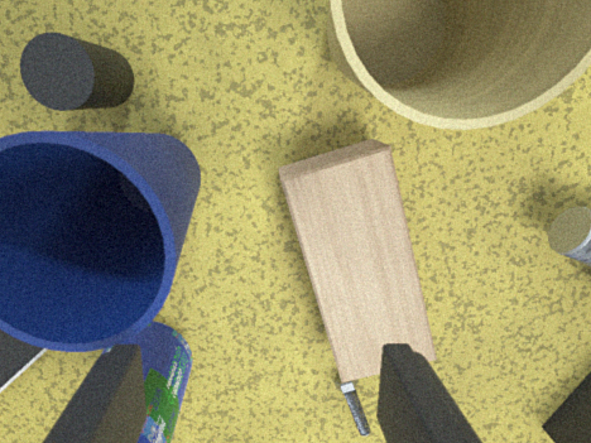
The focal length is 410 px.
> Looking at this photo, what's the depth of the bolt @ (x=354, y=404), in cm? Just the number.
25.9
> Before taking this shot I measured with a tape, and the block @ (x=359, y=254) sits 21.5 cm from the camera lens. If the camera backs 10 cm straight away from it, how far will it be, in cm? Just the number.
31.5
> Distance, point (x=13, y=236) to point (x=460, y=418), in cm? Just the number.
15
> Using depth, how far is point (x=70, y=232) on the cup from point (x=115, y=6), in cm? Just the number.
12.1
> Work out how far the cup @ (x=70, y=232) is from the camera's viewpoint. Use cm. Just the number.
17.2
